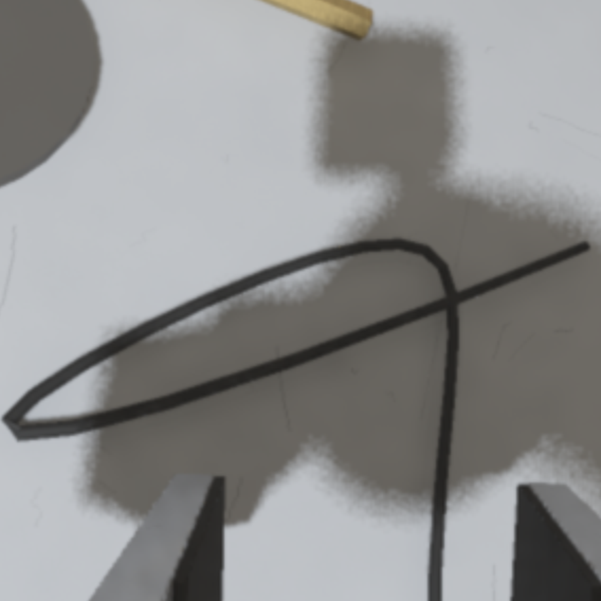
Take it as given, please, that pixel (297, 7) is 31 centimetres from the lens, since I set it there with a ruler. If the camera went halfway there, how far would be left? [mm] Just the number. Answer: 155
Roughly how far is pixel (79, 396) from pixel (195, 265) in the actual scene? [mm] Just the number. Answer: 56
